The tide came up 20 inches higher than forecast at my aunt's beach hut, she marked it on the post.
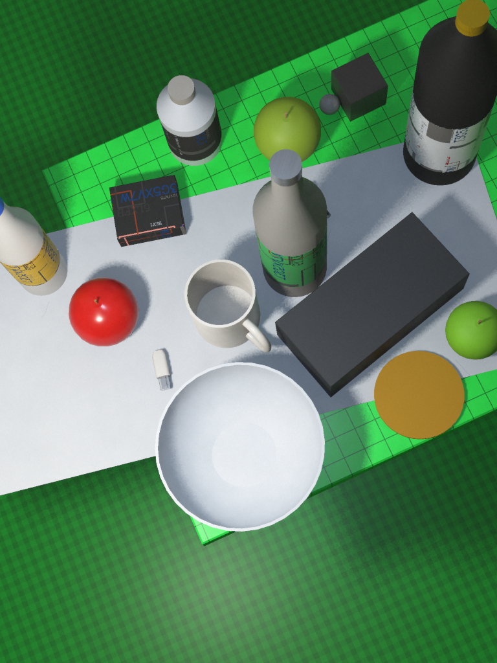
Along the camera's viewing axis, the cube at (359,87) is 50.5 inches out.
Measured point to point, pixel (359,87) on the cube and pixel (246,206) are 7.6 inches apart.
